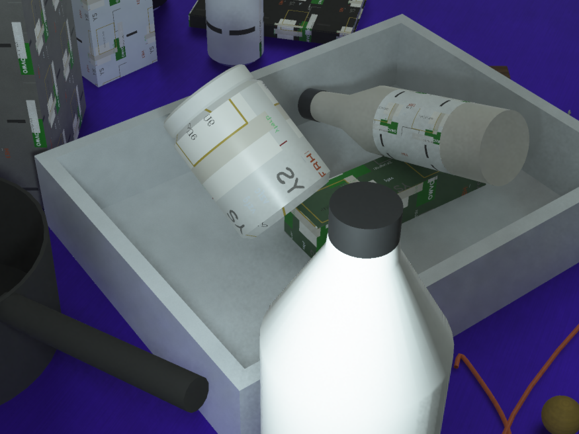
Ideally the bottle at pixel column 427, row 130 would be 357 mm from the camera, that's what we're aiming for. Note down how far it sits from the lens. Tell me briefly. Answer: 797 mm, roughly.
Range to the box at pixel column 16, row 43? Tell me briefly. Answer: Depth: 781 mm.
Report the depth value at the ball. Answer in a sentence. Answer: The depth is 677 mm.
